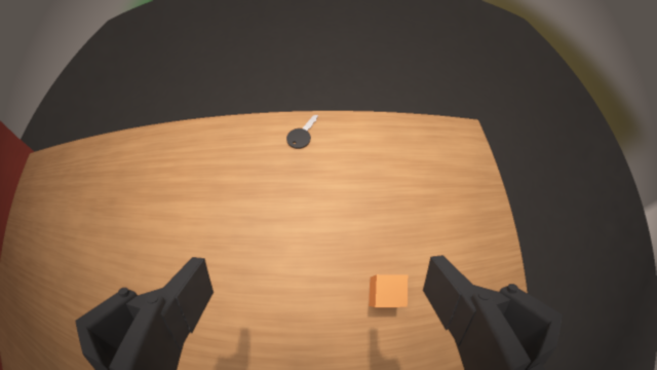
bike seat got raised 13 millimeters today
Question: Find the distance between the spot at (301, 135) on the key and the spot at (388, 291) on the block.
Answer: Approximately 189 millimeters

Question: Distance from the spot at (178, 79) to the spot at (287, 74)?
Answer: Approximately 929 millimeters

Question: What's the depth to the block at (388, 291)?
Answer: Approximately 180 millimeters

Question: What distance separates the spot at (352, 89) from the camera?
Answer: Approximately 1511 millimeters

